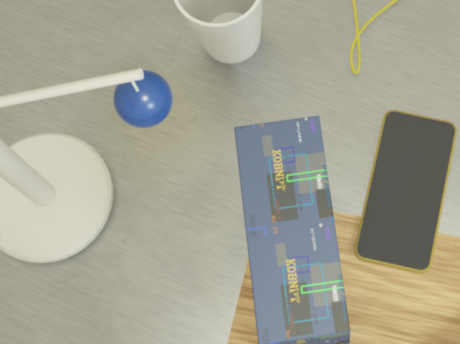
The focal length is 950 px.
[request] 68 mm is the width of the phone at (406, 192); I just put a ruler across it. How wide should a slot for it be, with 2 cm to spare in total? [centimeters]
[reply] 8.8 cm
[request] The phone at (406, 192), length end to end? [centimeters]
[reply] about 14.1 cm
